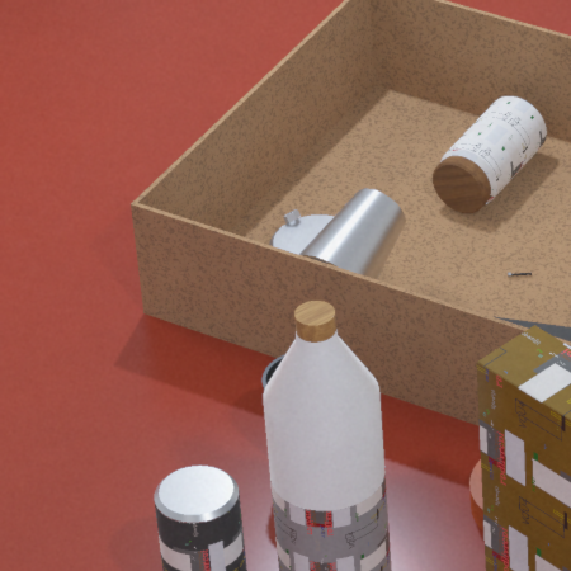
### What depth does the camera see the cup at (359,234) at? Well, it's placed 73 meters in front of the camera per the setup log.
About 3.03 meters, going by the photo. Is 73 meters a typo?

